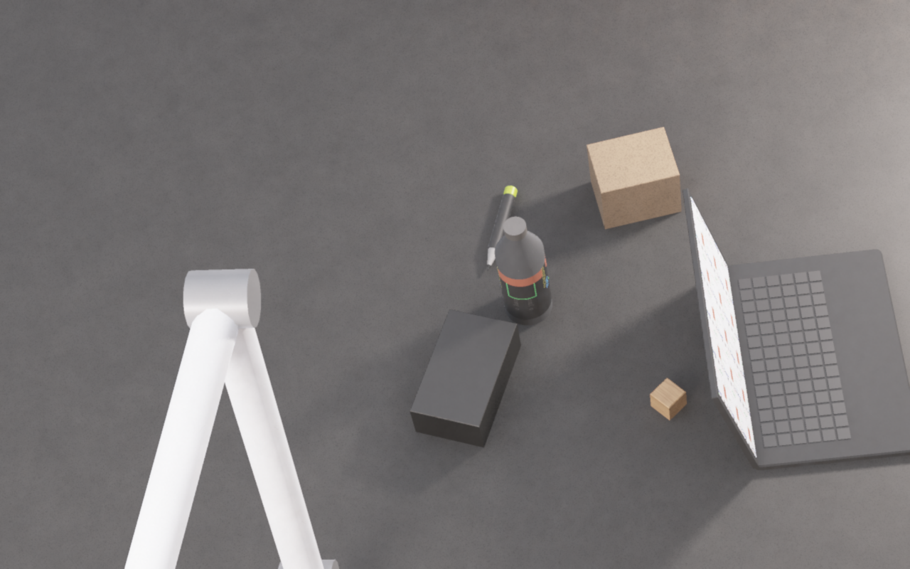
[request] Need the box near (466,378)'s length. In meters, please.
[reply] 0.17 m
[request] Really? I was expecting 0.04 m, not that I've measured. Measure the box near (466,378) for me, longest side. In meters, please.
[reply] 0.17 m
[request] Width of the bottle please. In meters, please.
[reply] 0.06 m
